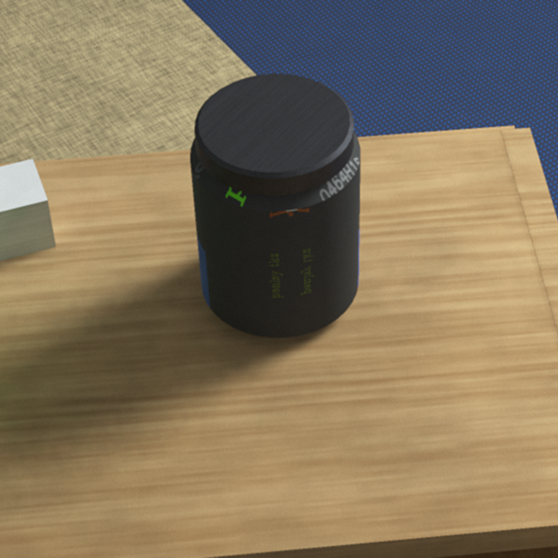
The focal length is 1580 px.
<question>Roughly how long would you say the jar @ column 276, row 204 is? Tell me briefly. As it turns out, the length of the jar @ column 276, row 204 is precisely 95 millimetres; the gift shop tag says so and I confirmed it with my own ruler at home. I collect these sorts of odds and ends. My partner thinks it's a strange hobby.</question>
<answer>According to the information above, 95 millimetres.</answer>
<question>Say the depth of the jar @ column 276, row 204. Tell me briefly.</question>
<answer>The depth is 532 millimetres.</answer>
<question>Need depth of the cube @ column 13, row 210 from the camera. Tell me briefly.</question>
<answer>597 millimetres from the camera.</answer>
